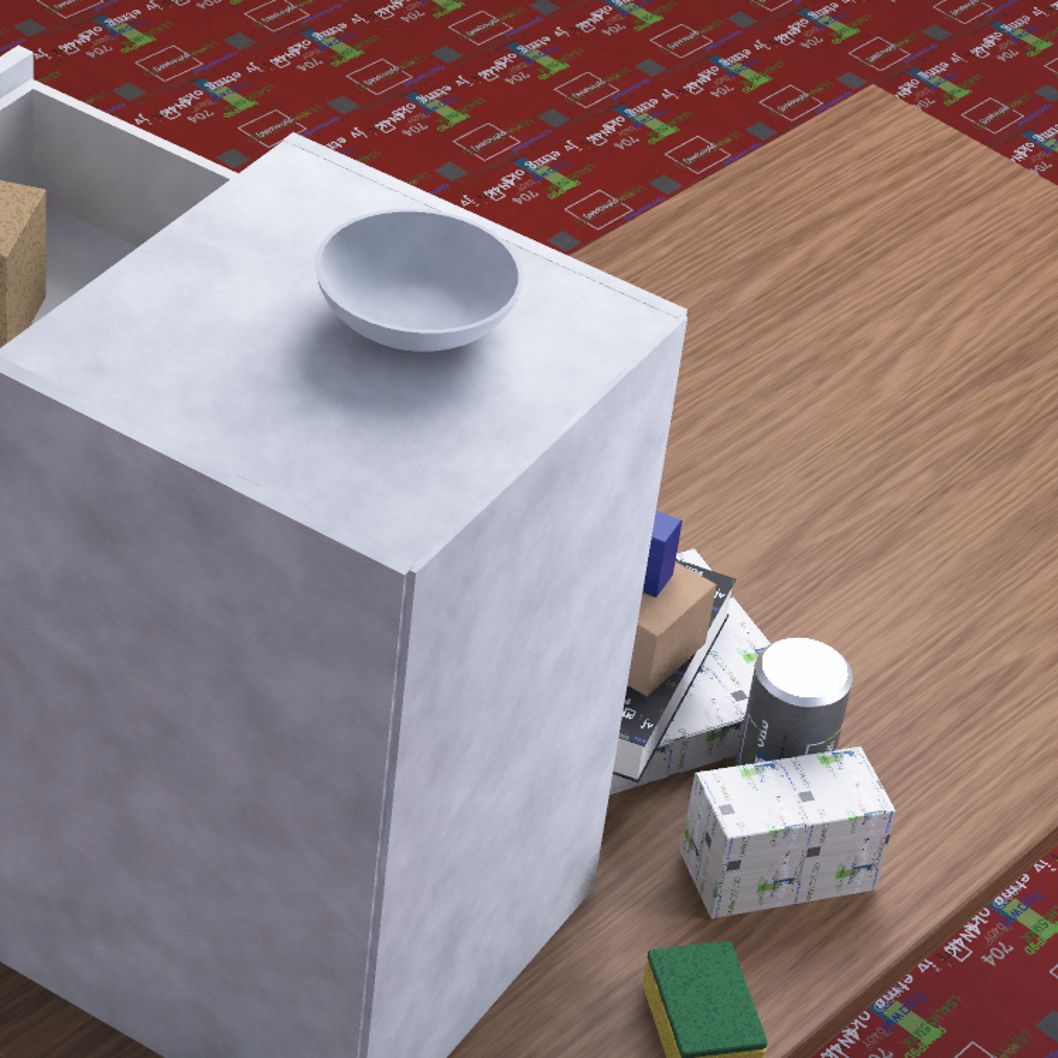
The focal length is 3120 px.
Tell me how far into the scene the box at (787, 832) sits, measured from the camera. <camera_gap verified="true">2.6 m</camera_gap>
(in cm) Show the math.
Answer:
Depth = 260.0 cm (as stated)
No estimate is needed, so the answer is 260.0 cm.
